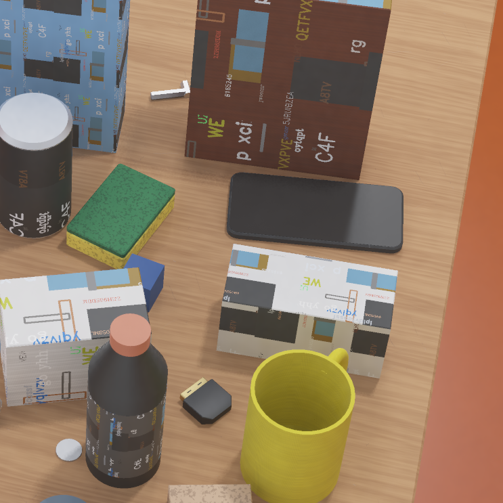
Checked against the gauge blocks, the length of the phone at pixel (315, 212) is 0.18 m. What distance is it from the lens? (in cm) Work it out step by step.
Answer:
True size = 18.0 cm (as stated)
Opposite edges: (228, 204), (402, 220)
Apparent size = sqrt((402 - 228)^2 + (220 - 204)^2) = 175 px
Focal length: about 1940 px
Depth = focal length * true size / apparent size = 1940 * 18.0 / 175 = 199.5 cm
